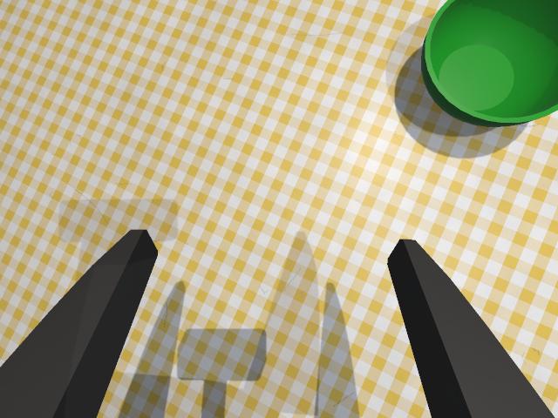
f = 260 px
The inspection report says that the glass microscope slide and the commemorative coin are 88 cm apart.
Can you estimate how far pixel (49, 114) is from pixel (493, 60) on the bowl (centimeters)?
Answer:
About 35 cm.
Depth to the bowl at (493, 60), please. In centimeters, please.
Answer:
About 18.3 cm.
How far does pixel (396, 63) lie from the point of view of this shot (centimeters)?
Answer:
About 19.5 cm.
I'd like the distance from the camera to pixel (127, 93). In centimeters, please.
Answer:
About 22 cm.
